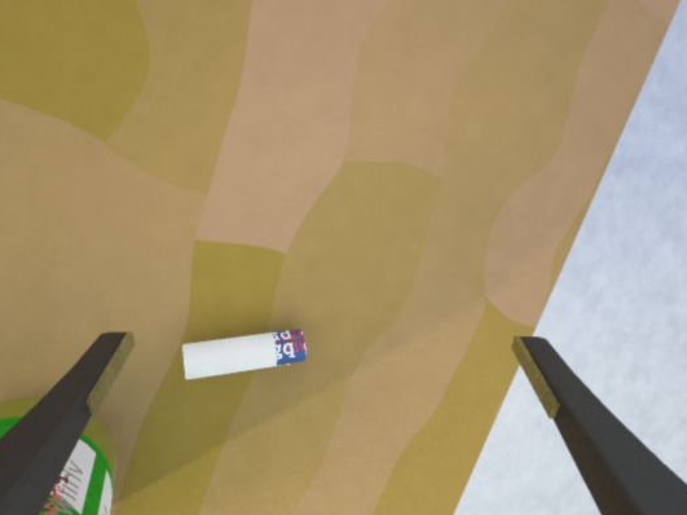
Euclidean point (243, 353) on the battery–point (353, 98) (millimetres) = 115
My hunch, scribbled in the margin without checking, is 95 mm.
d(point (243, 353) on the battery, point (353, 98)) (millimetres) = 115
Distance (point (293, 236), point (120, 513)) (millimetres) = 143
